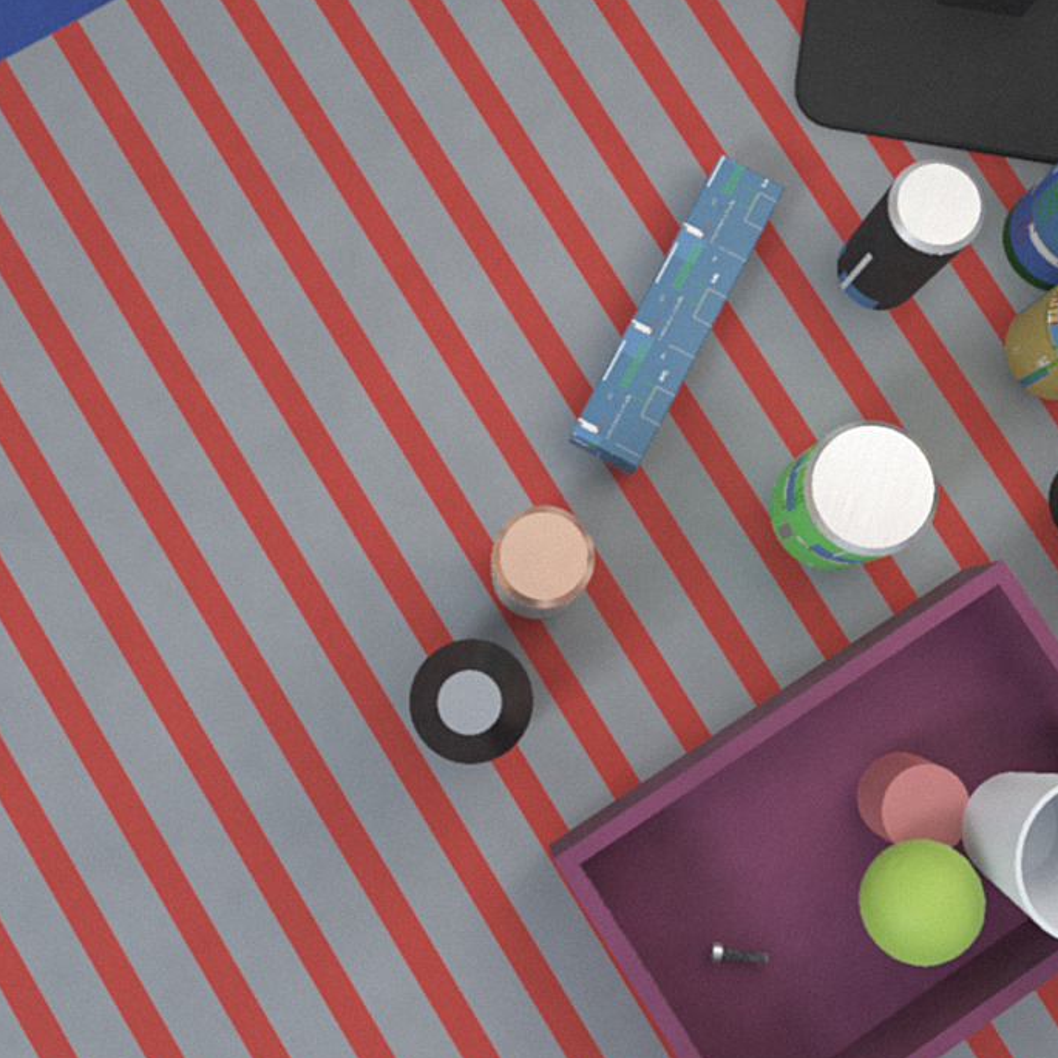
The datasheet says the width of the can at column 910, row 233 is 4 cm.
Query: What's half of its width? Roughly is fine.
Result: Going by the figure you gave, it's 2 cm.
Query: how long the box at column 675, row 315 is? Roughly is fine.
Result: 16 cm end to end.
